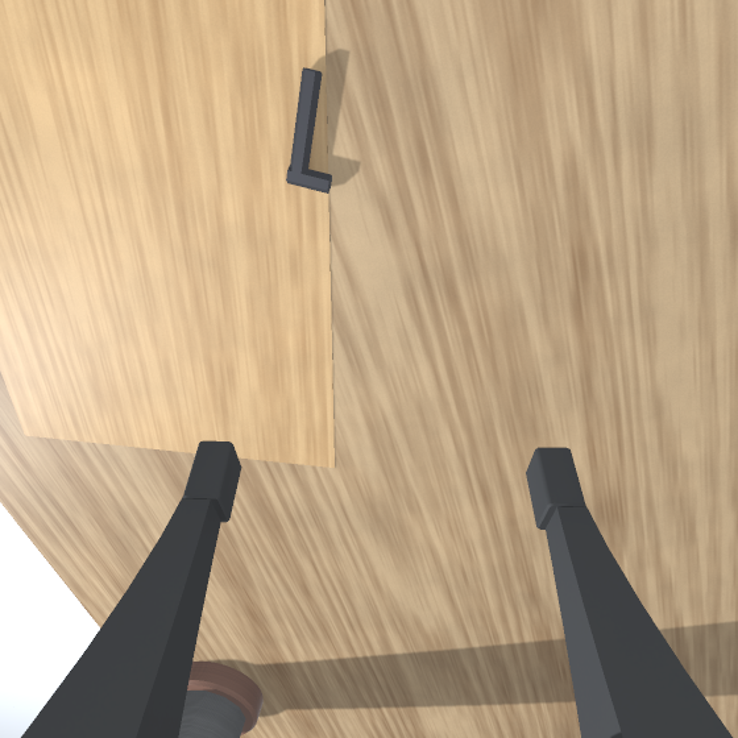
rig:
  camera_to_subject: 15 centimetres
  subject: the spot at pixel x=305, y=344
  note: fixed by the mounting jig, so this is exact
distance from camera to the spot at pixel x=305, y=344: 15 centimetres
